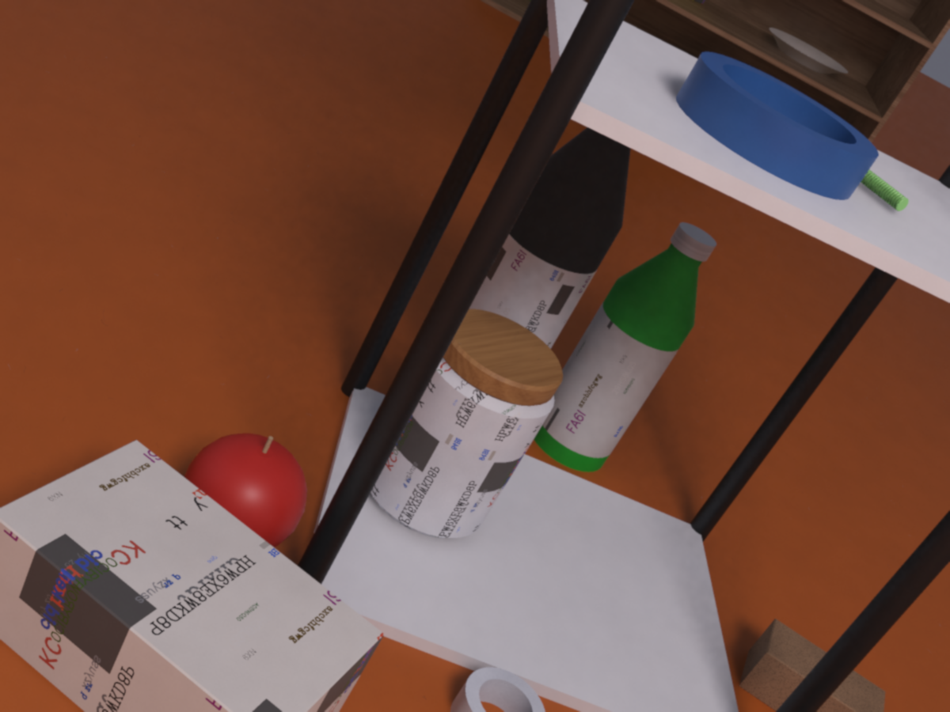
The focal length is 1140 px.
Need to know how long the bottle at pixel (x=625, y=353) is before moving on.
about 8.1 inches
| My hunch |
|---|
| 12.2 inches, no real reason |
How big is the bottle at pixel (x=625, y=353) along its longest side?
about 8.1 inches
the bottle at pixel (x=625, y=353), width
about 2.5 inches
